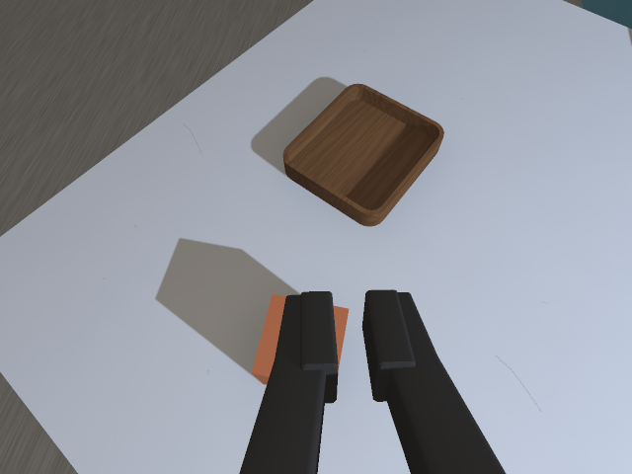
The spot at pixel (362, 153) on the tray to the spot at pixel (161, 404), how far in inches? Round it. Approximately 8 in.
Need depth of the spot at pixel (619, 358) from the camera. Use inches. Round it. Approximately 9 in.
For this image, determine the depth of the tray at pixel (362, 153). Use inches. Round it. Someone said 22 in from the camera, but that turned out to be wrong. Approximately 12 in.
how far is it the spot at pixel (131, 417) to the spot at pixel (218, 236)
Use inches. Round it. Approximately 5 in.
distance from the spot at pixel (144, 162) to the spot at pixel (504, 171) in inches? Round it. Approximately 11 in.
